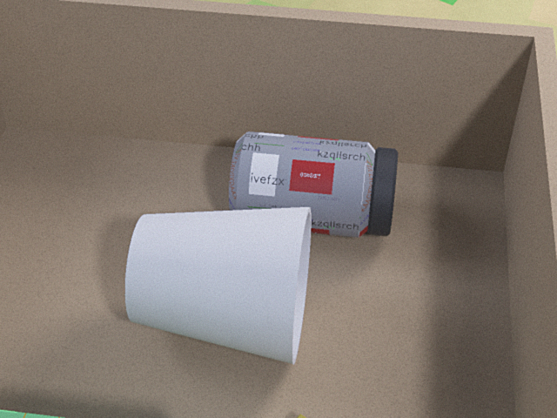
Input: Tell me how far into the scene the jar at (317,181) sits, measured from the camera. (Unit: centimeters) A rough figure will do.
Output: about 59 centimeters
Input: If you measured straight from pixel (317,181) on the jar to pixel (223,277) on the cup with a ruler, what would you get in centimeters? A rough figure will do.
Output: about 11 centimeters
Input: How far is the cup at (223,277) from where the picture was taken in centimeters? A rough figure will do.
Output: about 51 centimeters
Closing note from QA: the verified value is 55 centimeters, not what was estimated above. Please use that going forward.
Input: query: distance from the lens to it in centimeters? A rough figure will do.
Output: 55 centimeters
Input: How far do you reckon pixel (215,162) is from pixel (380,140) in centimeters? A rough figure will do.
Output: about 13 centimeters
